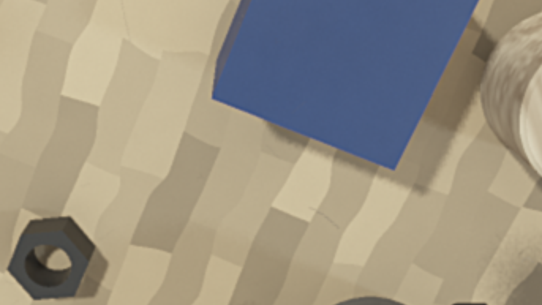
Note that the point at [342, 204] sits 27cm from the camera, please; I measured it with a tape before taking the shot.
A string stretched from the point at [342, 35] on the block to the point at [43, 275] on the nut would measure 14.3cm.
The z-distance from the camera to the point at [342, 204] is 27cm.
